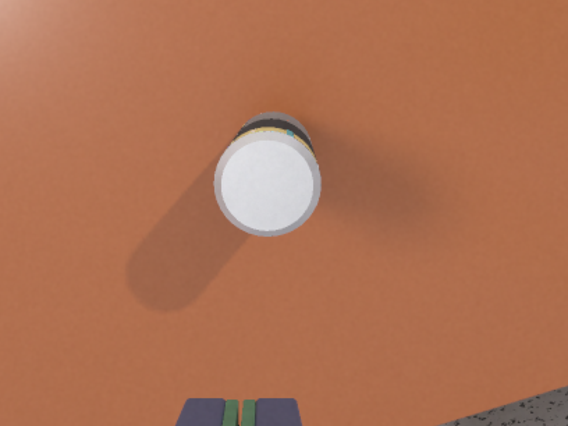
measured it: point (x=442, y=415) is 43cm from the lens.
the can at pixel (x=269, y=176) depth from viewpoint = 28cm
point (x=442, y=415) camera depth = 43cm
